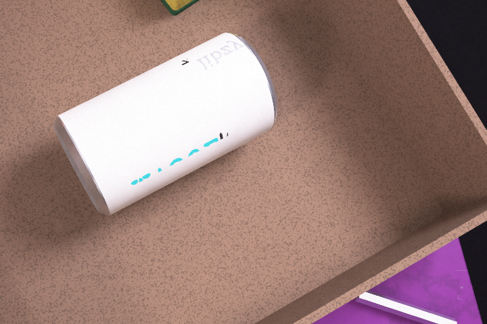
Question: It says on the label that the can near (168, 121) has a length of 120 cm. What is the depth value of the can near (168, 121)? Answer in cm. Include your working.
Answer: 120 cm can't be right, so I'll go by the picture.
Physical size ≈ 12.2 cm
Opposite edges: (74, 170), (267, 73)
Size in pixels = sqrt((267 - 74)^2 + (170 - 73)^2) = 216 px
Focal length ≈ 580 px
Distance from the camera = focal length * physical size / size in pixels = 580 * 12.2 / 216 = 32.8 cm
